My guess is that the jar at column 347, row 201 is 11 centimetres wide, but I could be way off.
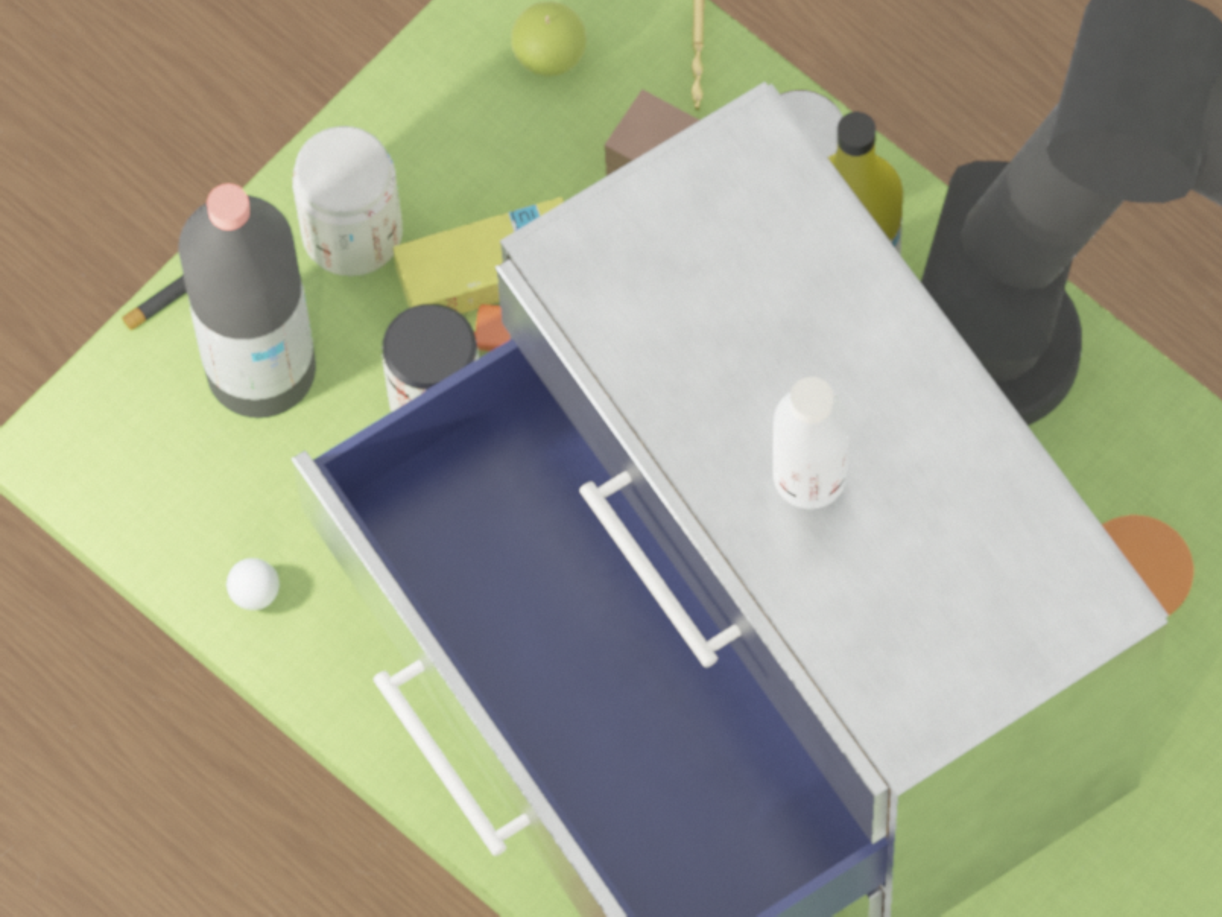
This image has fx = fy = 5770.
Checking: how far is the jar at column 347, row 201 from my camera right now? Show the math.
Physical span ≈ 7.9 cm
Endpoints: (298, 209), (397, 192)
Span in the image = sqrt((397 - 298)^2 + (209 - 192)^2) = 100 px
Distance from the camera = focal length * physical span / span in the image = 5770 * 7.9 / 100 = 455.8 cm
